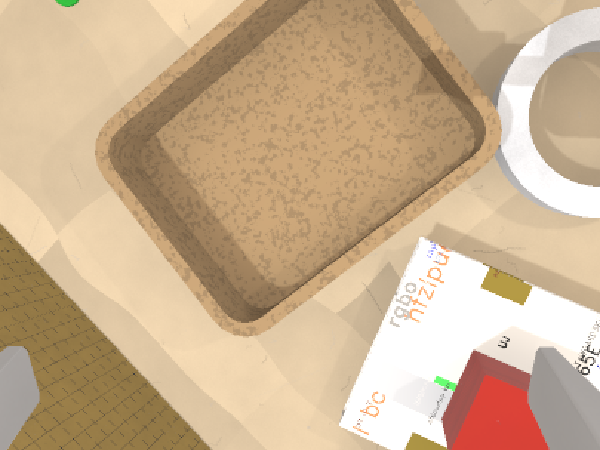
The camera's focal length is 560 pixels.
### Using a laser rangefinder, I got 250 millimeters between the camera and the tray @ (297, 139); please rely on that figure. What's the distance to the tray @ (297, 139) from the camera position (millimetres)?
250 millimeters

